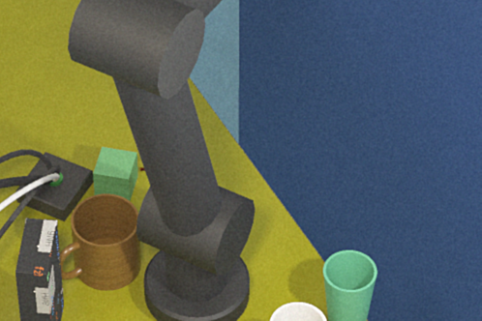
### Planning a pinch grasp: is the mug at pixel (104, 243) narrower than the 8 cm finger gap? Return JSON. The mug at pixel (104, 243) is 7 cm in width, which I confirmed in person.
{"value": true}

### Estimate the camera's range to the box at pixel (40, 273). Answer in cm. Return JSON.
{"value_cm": 235}

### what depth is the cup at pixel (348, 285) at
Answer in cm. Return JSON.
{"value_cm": 245}

